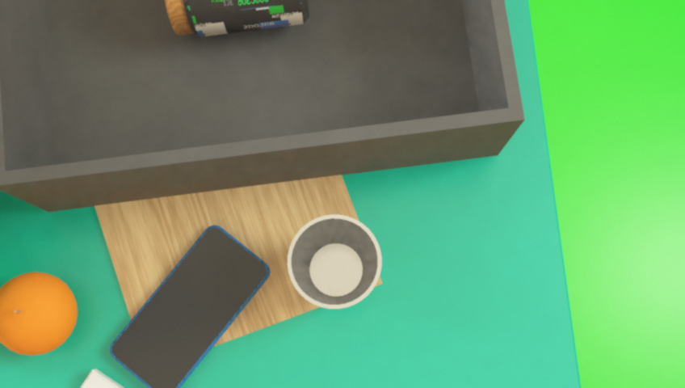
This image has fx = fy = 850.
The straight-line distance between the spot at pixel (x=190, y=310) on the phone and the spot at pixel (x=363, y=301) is 14.8 cm.
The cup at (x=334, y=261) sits 73.2 cm from the camera.
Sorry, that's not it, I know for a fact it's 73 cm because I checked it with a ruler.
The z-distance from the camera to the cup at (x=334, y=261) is 73 cm.
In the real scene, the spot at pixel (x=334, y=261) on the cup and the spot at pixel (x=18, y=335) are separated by 26.1 cm, point to point.
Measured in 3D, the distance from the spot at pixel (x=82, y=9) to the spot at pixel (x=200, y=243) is 24.6 cm.
